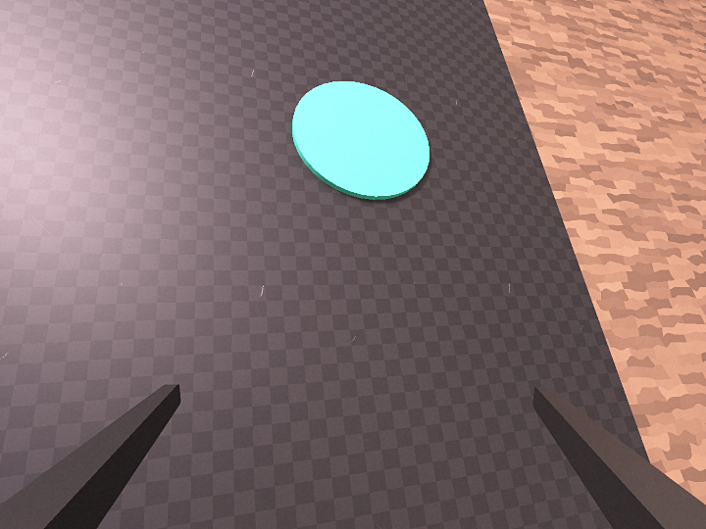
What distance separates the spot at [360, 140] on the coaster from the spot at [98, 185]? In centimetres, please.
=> Measured point to point, the spot at [360, 140] on the coaster and the spot at [98, 185] are 15.7 centimeters apart.
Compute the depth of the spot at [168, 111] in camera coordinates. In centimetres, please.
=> The spot at [168, 111] sits 25.9 centimeters from the camera.
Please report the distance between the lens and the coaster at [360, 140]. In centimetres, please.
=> Relative to the camera, the coaster at [360, 140] sits at a depth of 28.8 centimeters.
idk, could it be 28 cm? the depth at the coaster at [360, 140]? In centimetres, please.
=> The camera sees the coaster at [360, 140] at a depth of 28.8 centimeters.
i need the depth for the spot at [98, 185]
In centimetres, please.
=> The z-distance from the camera to the spot at [98, 185] is 22.7 centimeters.
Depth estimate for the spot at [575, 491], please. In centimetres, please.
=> Along the camera's viewing axis, the spot at [575, 491] is 23.4 centimeters out.
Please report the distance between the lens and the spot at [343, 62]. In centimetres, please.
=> Relative to the camera, the spot at [343, 62] sits at a depth of 32.1 centimeters.
